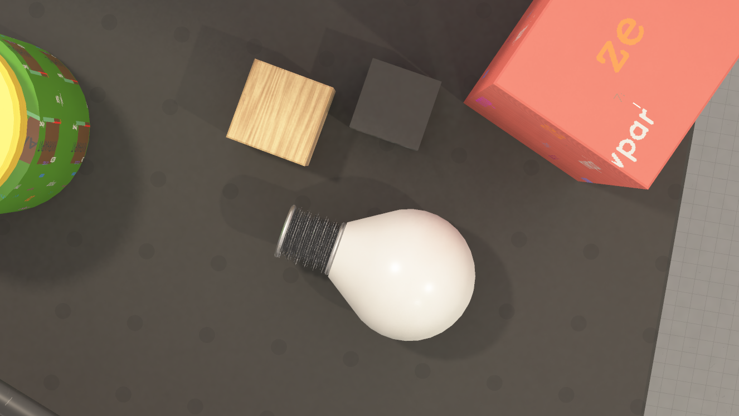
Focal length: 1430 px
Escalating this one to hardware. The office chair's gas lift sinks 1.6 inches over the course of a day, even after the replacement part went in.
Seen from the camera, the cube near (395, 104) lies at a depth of 25.1 inches.
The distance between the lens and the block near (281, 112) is 25 inches.
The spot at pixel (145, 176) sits 26.5 inches from the camera.
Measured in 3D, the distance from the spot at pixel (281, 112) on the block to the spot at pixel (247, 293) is 3.7 inches.
